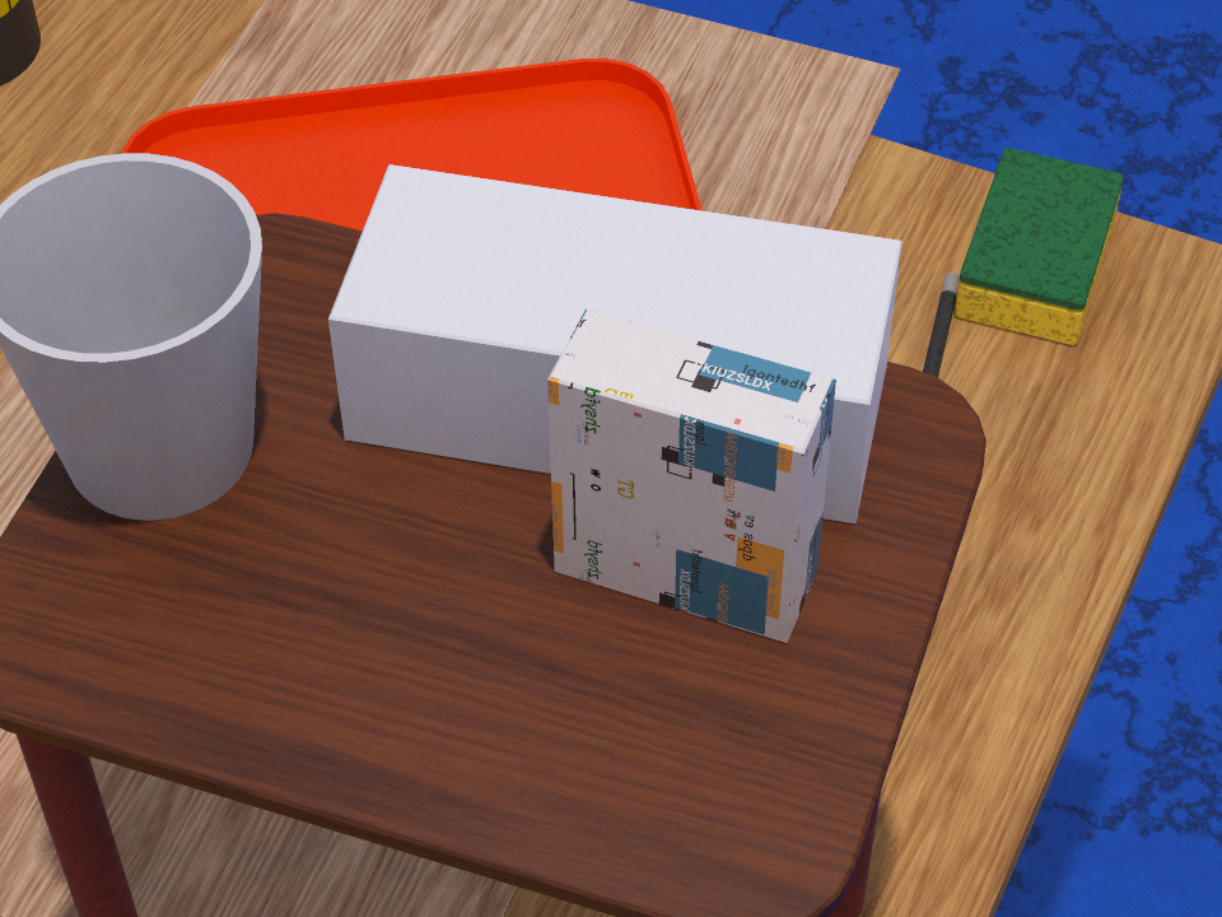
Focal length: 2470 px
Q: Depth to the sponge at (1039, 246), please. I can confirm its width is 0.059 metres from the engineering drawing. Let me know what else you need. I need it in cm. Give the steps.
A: True size = 5.9 cm (as stated)
Edge pixels: (976, 226), (1099, 263)
Size in pixels = √((1099 - 976)² + (263 - 226)²) = 128 px
Depth = focal length · true size / size in pixels = 2470 · 5.9 / 128 = 113.9 cm
